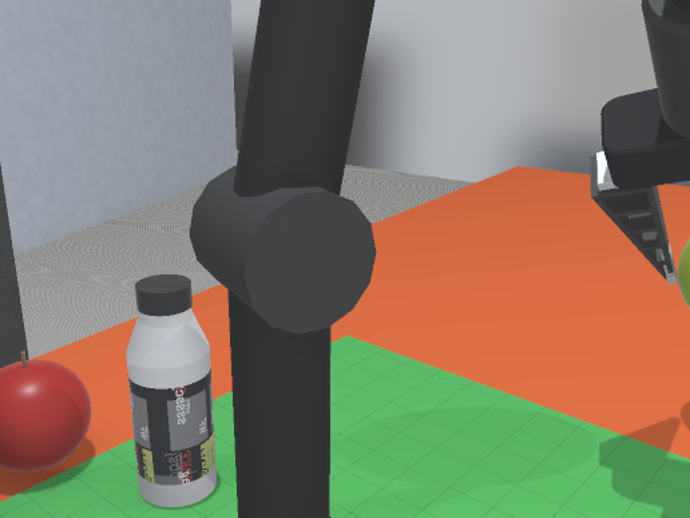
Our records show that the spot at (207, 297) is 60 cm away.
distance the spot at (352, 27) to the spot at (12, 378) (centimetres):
25
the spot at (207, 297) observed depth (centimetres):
60
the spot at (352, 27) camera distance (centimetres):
21
